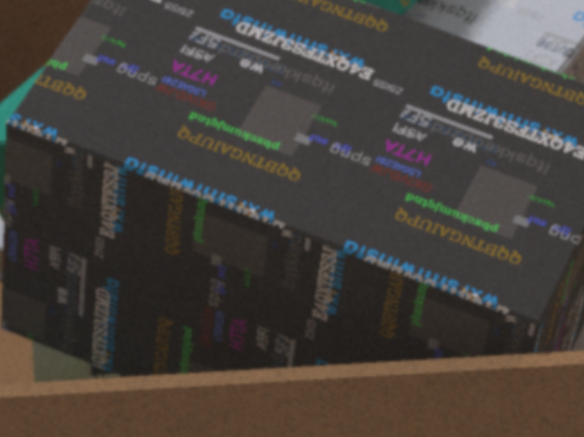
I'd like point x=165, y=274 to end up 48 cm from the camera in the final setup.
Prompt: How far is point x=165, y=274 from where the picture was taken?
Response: Somewhere near 63.9 cm.

